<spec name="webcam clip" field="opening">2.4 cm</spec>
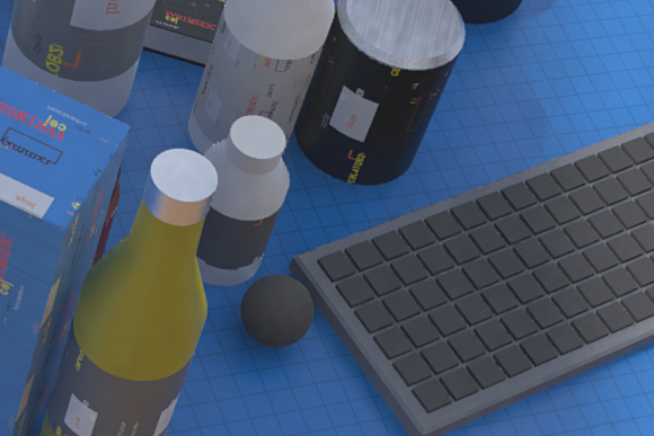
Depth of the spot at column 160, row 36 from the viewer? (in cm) 136.1 cm
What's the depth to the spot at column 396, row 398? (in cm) 123.8 cm
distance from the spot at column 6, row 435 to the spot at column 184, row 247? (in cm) 16.8 cm
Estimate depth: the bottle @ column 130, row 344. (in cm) 105.6 cm
